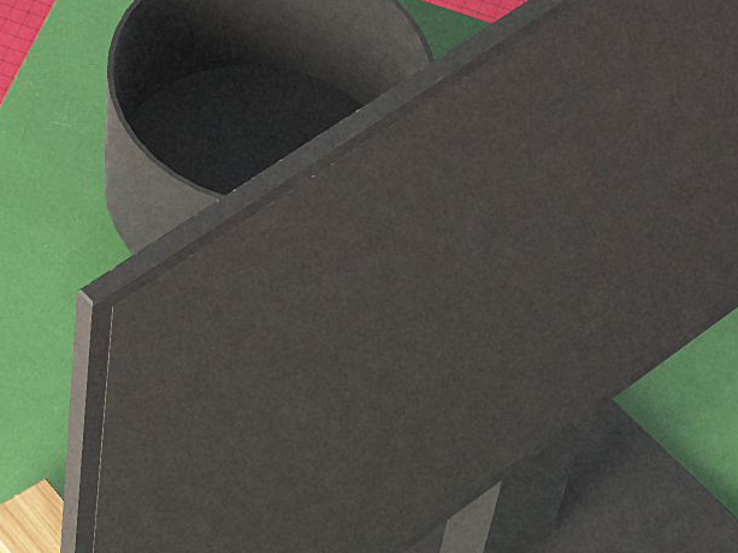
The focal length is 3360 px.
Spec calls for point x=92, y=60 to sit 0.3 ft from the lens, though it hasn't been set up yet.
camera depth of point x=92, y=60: 6 ft.
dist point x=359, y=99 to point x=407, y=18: 0.3 ft.
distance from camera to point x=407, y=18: 5.7 ft.
